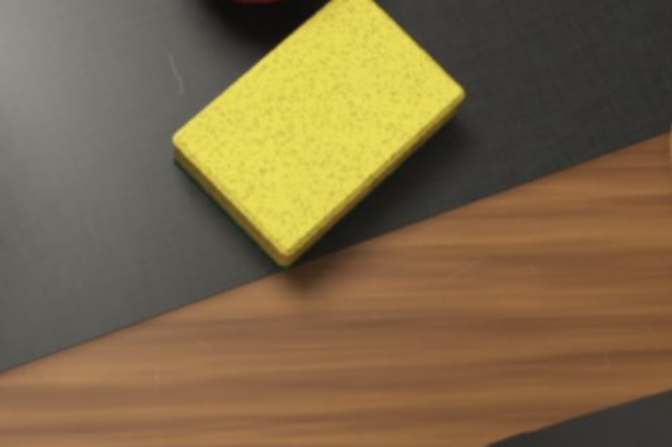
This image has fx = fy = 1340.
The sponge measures 6.3cm across.
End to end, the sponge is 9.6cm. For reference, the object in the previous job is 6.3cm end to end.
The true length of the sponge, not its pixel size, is 9.6cm.
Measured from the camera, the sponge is 49cm away.
